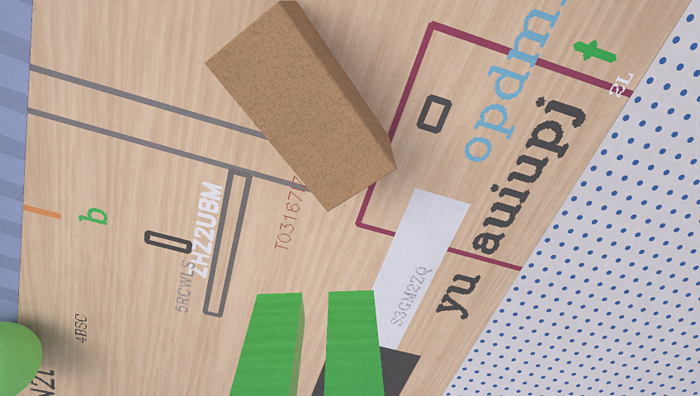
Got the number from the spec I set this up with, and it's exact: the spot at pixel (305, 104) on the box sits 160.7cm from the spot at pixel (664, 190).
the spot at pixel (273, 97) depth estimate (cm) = 20.1
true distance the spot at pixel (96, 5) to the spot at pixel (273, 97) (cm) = 13.8
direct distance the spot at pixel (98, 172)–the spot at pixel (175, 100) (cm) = 8.6
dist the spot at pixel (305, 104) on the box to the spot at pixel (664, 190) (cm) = 160.7
